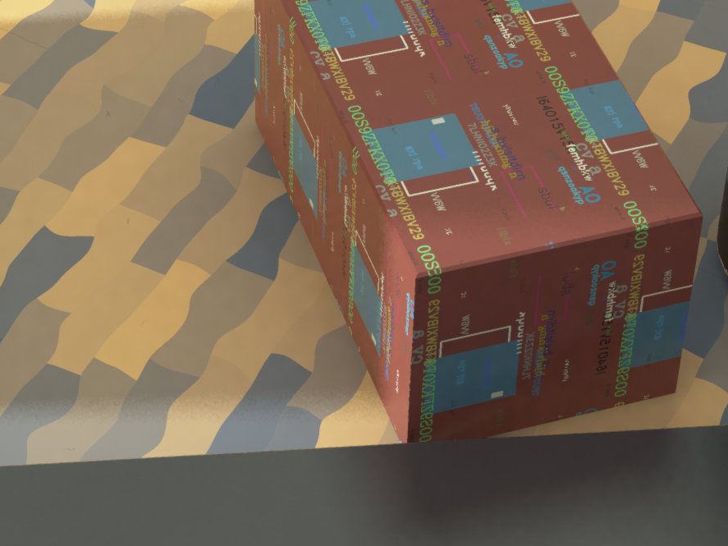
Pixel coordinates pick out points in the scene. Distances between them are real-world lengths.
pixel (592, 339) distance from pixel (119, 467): 123 mm
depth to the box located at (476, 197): 641 mm
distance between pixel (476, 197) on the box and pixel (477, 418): 61 mm
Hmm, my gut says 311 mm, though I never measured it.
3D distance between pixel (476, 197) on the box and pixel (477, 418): 61 mm
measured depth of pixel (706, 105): 768 mm
